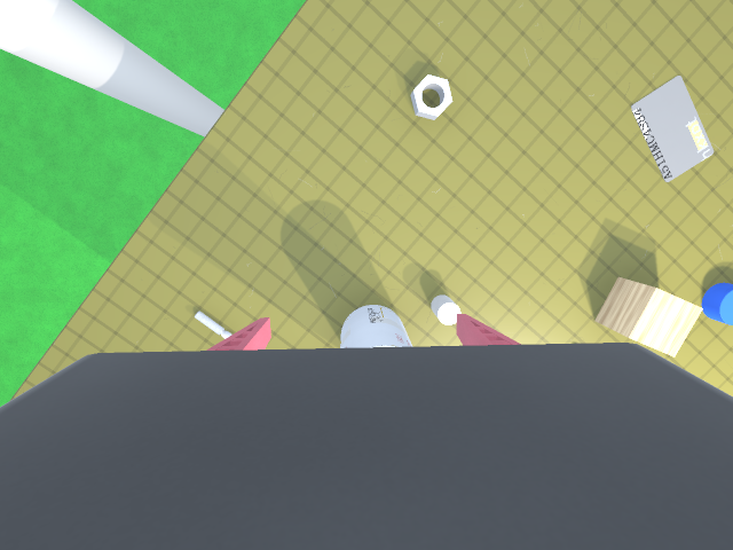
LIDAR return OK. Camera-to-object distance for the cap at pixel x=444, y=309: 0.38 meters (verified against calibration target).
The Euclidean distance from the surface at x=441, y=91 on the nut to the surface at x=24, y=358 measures 1.62 meters.
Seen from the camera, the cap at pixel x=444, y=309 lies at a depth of 0.38 meters.
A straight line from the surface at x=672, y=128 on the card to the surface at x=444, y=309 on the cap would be 0.29 meters long.
